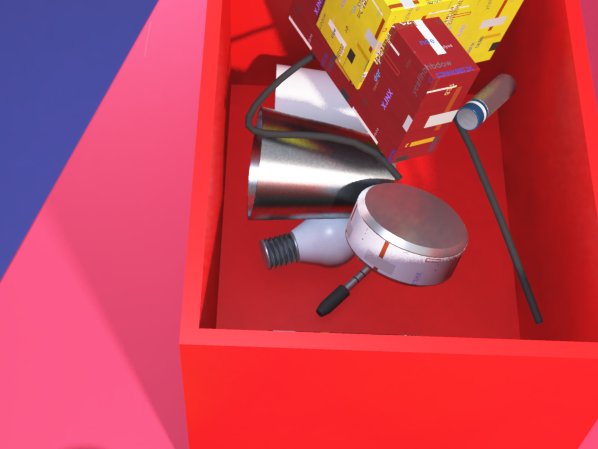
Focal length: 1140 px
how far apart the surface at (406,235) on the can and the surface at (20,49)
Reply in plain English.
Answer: As the crow flies, the surface at (406,235) on the can to the surface at (20,49) is 1.379 meters.
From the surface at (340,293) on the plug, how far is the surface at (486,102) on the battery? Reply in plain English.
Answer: Straight-line distance, the surface at (340,293) on the plug to the surface at (486,102) on the battery: 0.191 meters.
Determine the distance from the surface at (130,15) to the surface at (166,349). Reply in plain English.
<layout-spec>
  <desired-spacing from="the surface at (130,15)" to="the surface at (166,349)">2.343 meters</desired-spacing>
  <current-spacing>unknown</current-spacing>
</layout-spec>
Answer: The straight-line distance between the surface at (130,15) and the surface at (166,349) is 1.29 meters.
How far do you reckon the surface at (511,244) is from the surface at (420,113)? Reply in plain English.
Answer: A string stretched from the surface at (511,244) to the surface at (420,113) would measure 0.11 meters.
